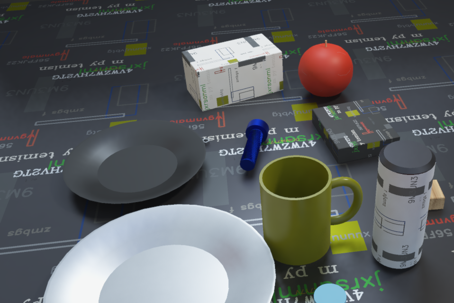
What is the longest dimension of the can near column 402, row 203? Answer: Approx. 138 millimeters.
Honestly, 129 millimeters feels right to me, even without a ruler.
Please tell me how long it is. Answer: Approx. 138 millimeters.
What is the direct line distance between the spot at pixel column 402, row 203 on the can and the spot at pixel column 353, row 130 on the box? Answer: Approx. 245 millimeters.
